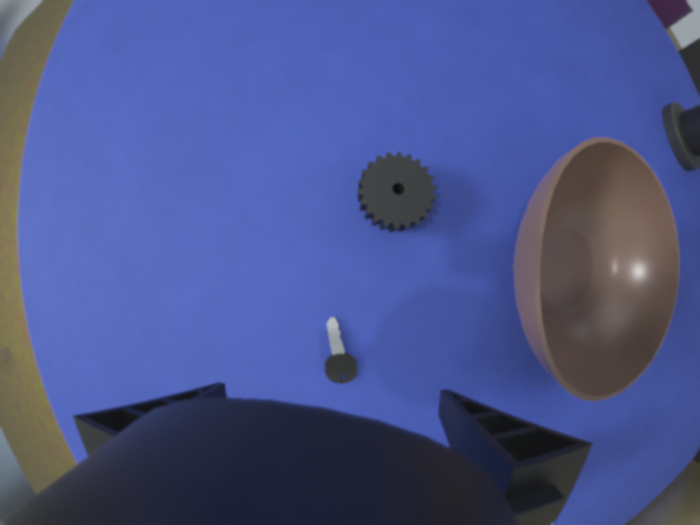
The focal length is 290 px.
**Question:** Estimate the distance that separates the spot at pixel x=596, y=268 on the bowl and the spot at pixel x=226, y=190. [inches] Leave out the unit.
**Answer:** 10.9

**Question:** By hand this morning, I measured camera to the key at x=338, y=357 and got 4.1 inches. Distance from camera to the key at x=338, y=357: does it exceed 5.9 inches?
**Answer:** no

